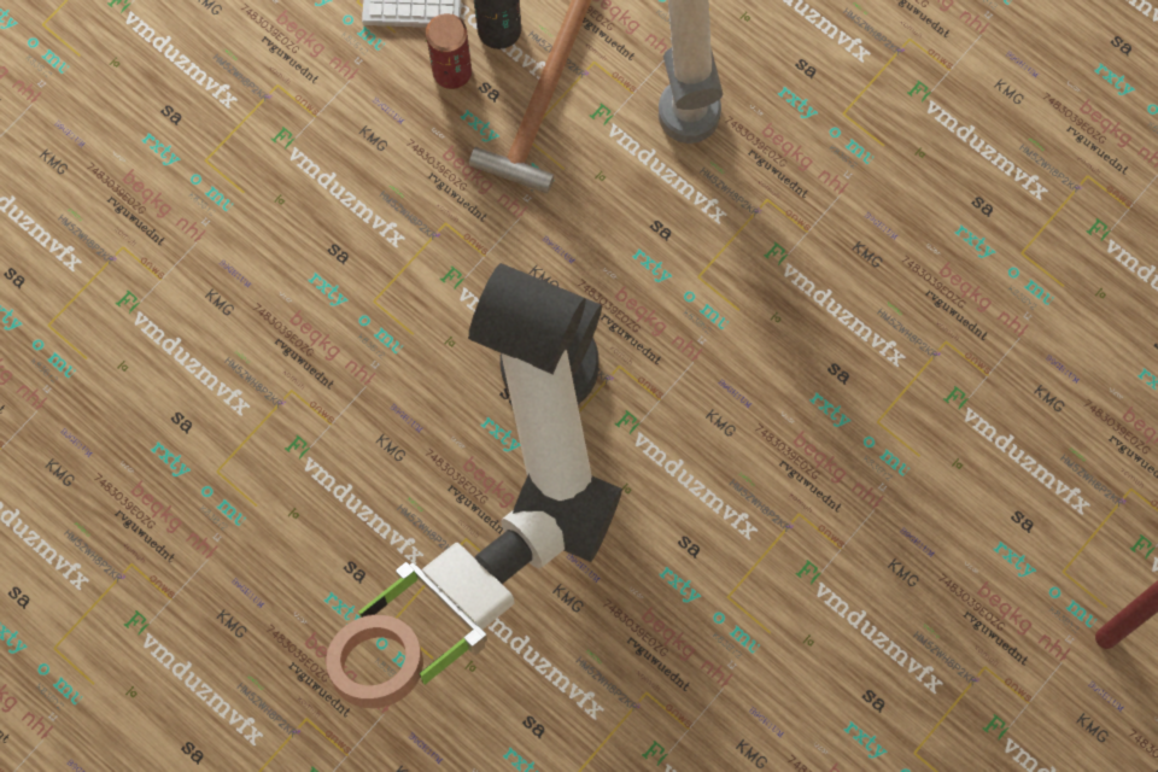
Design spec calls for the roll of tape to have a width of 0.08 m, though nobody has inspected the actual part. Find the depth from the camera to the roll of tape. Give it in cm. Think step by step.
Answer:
Real span: about 10.7 cm
Edge pixels: (330, 679), (418, 644)
Span in the image = sqrt((418 - 330)^2 + (679 - 644)^2) = 95 px
Focal length: about 2430 px
Depth = focal length * real span / span in the image = 2430 * 10.7 / 95 = 273.7 cm
